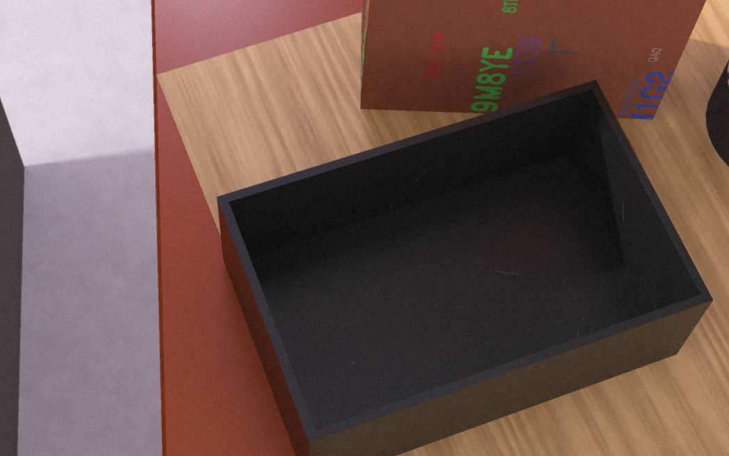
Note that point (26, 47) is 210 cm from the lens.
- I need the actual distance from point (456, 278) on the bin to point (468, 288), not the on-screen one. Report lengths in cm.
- ~0.9 cm
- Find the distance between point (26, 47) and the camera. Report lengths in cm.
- 210 cm
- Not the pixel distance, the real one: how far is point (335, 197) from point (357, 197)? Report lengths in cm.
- ~1.6 cm
